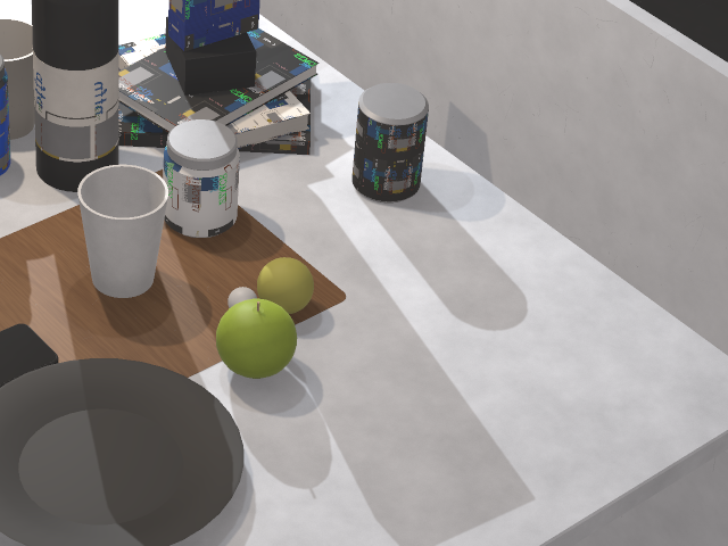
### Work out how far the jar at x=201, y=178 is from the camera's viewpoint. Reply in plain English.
Roughly 2.21 metres from the viewpoint.

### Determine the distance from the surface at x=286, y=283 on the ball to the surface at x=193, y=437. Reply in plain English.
Just about 0.2 metres.

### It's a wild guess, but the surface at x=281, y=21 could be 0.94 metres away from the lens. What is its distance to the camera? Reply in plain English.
Roughly 2.77 metres from the viewpoint.

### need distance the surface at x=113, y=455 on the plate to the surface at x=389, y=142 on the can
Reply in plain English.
Estimated: 0.48 metres.

